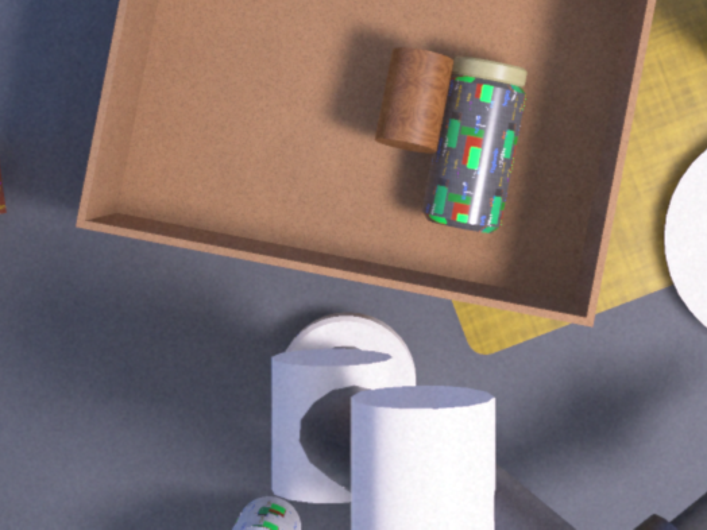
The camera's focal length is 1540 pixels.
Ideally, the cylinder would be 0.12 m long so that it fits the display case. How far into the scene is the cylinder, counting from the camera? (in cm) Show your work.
Physical size ≈ 8.0 cm
Endpoints: (404, 149), (424, 50)
Apparent size = √((424 - 404)² + (149 - 50)²) = 101 px
Distance = focal length × physical size / apparent size = 1540 × 8.0 / 101 = 122.0 cm
